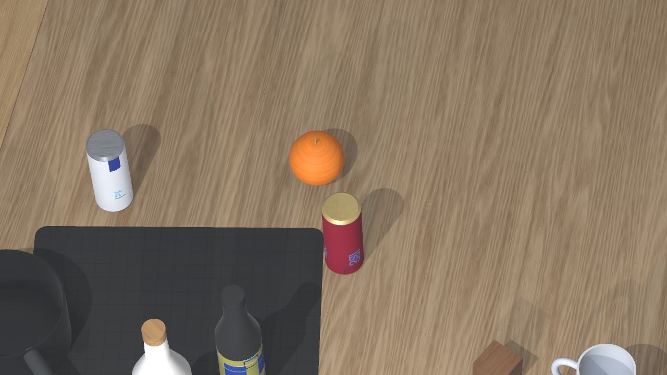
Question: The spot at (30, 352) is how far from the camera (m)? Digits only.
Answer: 3.81

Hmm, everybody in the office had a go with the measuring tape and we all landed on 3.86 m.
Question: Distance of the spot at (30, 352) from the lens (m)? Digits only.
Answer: 3.86

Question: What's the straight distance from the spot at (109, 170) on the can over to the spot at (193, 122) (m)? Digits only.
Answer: 0.21

